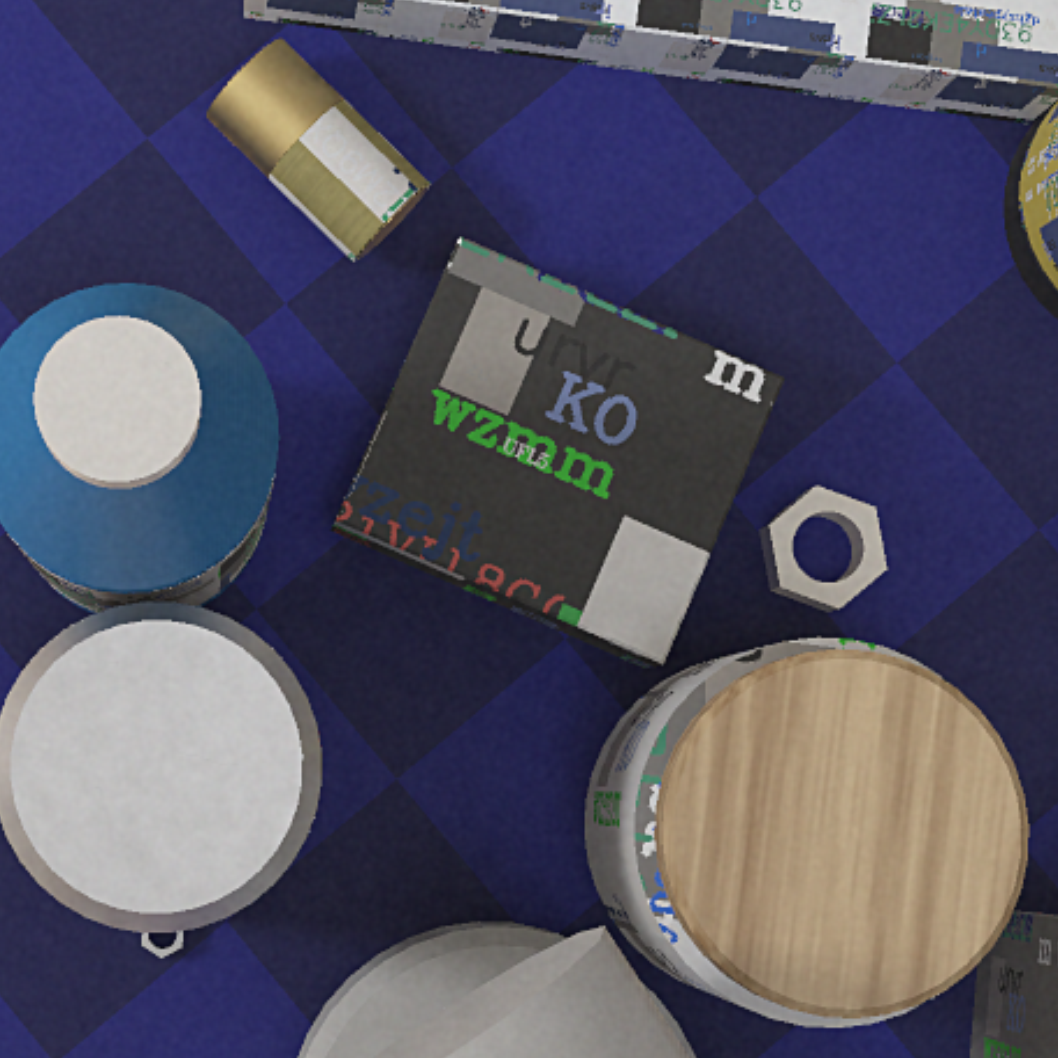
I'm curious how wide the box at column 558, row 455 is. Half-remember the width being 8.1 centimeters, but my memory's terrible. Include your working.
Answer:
Depth ≈ 70.9 cm
Edge pixels: (394, 383), (720, 525)
Size in pixels = √((720 − 394)² + (525 − 383)²) = 356 px
Focal length ≈ 3070 px
Real size = depth × size in pixels ÷ focal length = 70.9 × 356 ÷ 3070 = 8.2 cm
